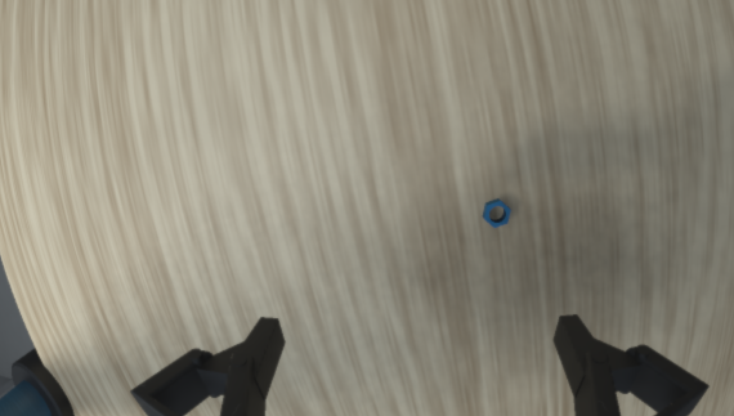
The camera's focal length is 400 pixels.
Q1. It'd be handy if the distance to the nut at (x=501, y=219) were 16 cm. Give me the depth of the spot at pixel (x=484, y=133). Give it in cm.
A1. 19.2

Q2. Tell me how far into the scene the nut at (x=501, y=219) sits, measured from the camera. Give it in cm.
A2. 19.7

